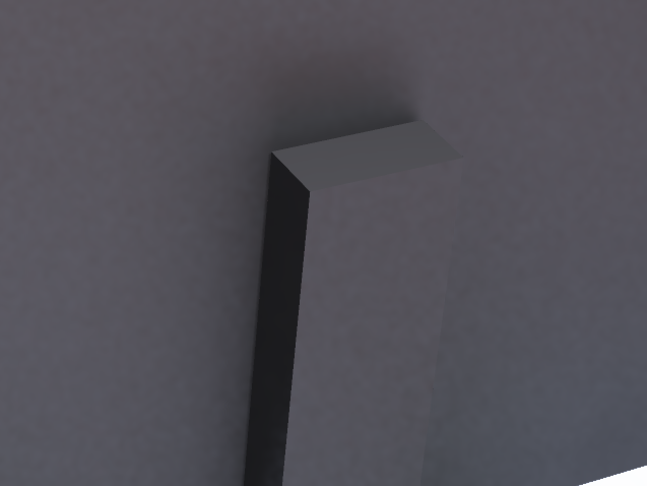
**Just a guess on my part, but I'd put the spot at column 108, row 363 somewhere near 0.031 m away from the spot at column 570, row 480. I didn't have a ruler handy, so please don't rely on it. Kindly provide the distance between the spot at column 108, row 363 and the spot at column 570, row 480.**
0.223 m

